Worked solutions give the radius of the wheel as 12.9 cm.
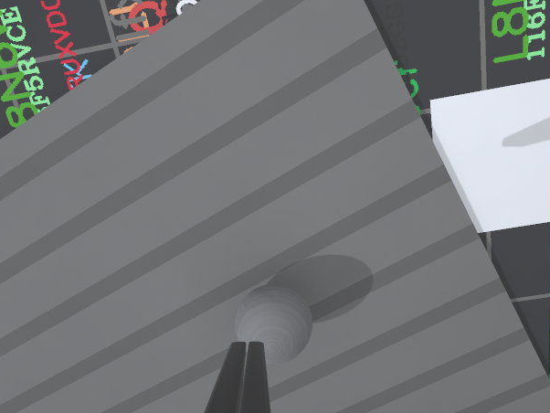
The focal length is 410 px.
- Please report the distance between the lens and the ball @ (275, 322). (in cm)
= 19.4
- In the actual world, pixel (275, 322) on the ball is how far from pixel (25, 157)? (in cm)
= 15
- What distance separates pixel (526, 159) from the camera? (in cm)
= 20.6
